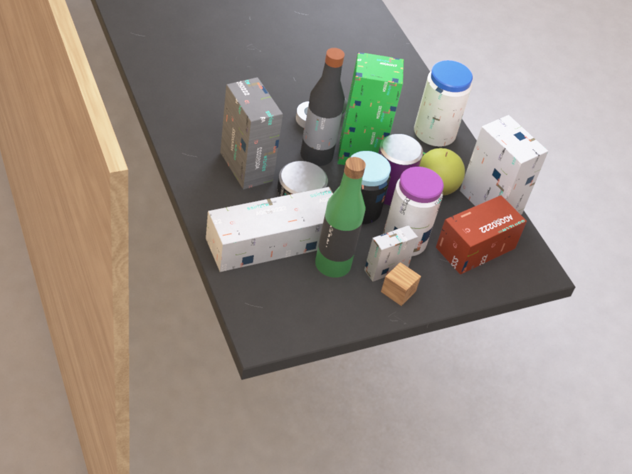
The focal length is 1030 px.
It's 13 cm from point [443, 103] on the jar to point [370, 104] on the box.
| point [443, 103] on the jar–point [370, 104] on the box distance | 13 cm |
